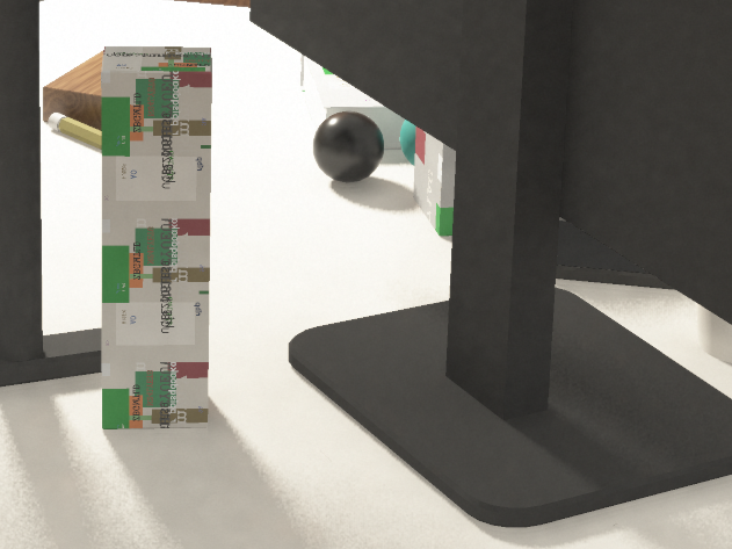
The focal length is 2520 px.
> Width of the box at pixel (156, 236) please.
48 mm
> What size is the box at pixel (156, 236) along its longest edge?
182 mm
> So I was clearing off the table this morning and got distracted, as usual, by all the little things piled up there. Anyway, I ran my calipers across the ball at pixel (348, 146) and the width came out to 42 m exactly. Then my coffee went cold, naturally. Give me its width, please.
That 42 m doesn't fit this picture. I'd estimate 42 mm.
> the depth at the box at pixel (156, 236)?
1157 mm
